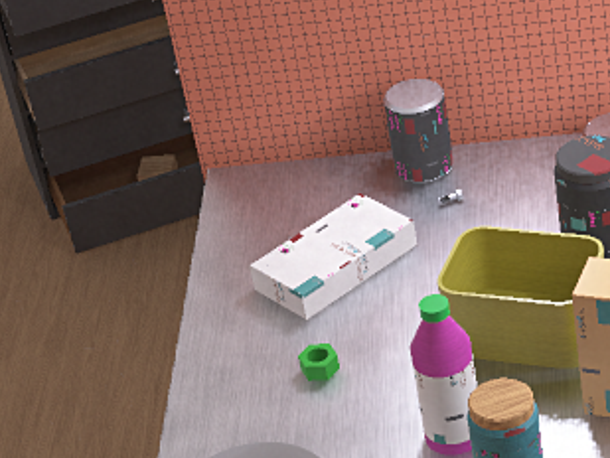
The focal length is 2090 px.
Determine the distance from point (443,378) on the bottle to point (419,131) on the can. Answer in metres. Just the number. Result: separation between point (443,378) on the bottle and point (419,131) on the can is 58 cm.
0.58
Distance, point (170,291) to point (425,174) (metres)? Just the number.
1.44
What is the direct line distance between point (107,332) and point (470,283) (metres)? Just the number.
1.63
